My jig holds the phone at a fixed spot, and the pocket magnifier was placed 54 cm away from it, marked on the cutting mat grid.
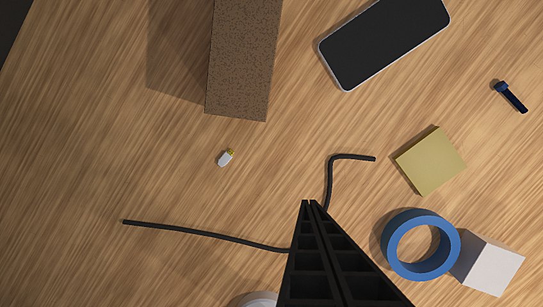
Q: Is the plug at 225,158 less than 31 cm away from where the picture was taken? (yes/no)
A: no
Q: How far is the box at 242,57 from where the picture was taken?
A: 28 cm
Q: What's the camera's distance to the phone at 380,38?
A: 33 cm
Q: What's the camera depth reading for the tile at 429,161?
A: 36 cm
